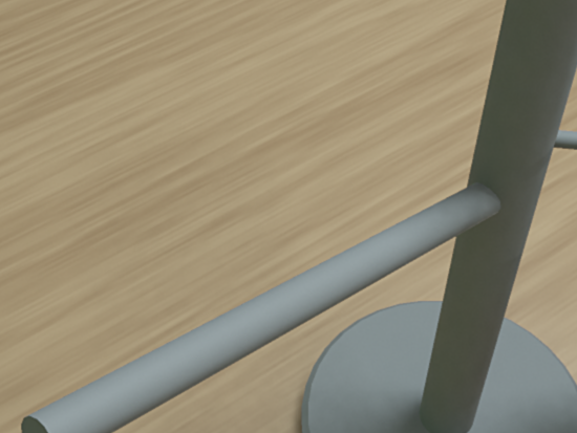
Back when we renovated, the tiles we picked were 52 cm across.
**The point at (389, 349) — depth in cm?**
51.3 centimetres

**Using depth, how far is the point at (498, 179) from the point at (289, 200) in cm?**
25.1 centimetres

